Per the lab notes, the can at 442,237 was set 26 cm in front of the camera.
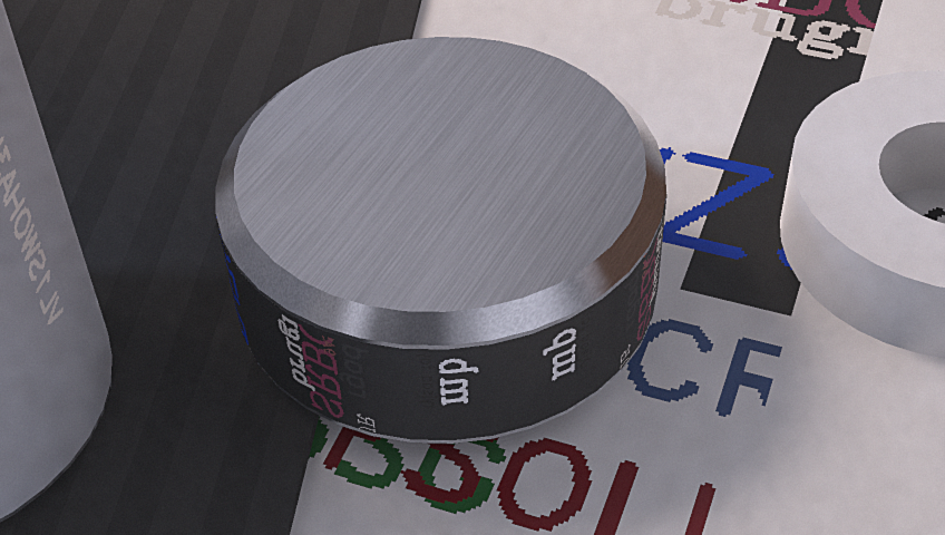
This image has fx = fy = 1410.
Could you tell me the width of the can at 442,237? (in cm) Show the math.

Depth ≈ 26.0 cm (from the question)
Endpoints: (221, 240), (662, 240)
Span in pixels = 662 − 221 = 441 px
Actual span = depth × span in pixels / focal length = 26.0 × 441 / 1410 = 8.1 cm
